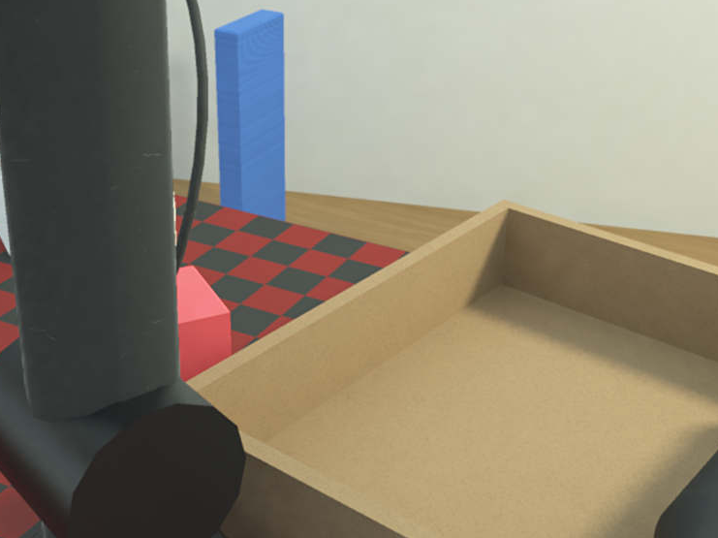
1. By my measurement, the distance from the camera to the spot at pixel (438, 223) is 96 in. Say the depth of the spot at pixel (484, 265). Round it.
29 in
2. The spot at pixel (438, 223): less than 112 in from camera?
yes
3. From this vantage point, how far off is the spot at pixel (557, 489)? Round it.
23 in
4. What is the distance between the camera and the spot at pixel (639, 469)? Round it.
23 in
